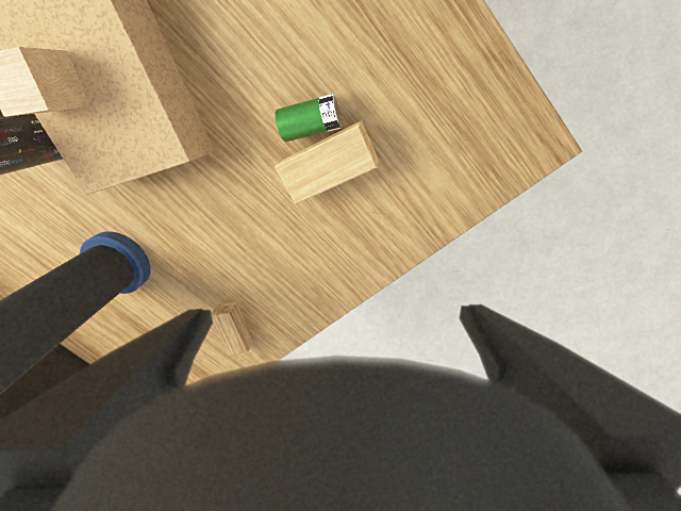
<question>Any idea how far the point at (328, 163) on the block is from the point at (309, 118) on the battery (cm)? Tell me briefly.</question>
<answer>Close to 4.6 centimetres.</answer>
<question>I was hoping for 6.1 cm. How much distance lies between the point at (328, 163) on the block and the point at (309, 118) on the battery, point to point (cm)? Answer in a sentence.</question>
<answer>That's roughly 4.6 centimetres.</answer>
